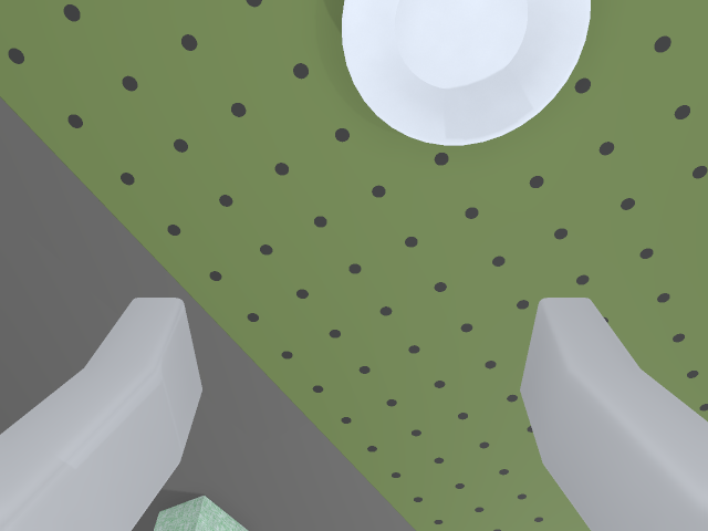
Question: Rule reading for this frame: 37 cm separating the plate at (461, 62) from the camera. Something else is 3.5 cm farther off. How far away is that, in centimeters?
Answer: 40.5 cm.

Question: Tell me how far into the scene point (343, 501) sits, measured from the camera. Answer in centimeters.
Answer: 197.5 cm.

